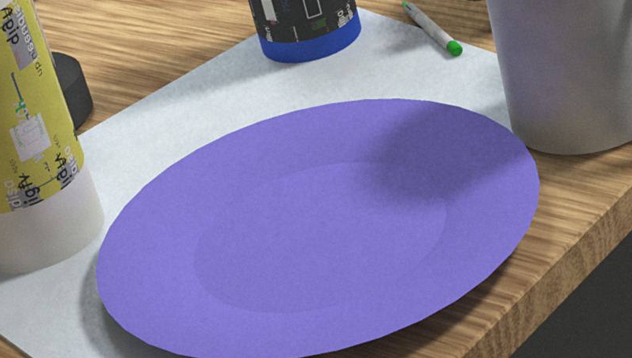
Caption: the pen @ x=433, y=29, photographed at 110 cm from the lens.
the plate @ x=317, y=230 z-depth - 94 cm
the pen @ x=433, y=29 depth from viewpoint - 110 cm
